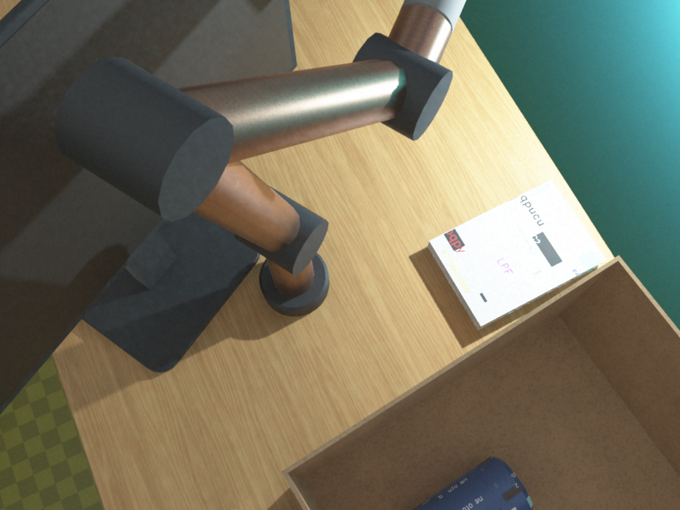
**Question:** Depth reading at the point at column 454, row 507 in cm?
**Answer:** approx. 75.9 cm

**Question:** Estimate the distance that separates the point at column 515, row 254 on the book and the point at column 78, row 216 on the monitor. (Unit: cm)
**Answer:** approx. 54.6 cm

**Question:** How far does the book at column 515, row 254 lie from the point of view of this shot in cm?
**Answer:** approx. 91.4 cm

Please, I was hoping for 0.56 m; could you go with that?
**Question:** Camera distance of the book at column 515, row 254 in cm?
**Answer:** approx. 91.4 cm

